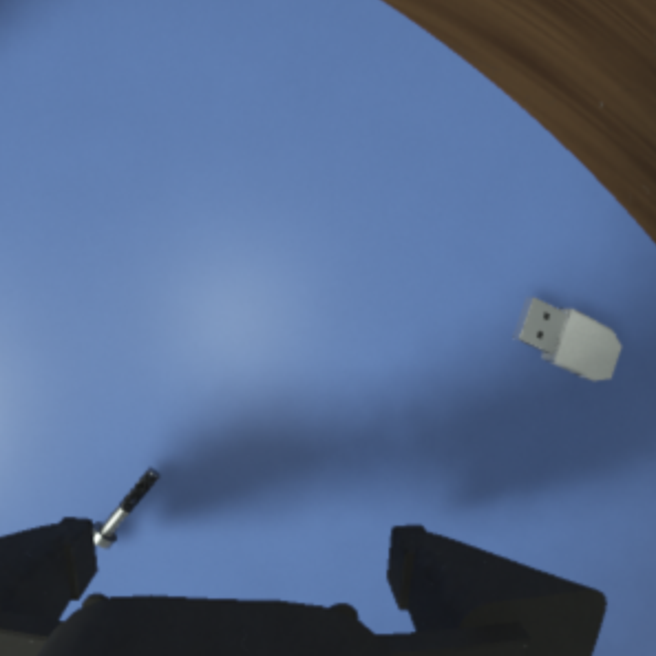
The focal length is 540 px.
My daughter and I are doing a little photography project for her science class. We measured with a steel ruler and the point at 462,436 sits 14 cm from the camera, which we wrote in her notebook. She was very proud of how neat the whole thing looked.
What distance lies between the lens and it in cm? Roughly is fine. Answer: 14 cm, going by the figure you gave.
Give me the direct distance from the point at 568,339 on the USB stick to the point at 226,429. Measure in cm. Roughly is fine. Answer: 9 cm
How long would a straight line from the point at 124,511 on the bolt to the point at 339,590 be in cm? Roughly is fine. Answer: Straight line: 6 cm.
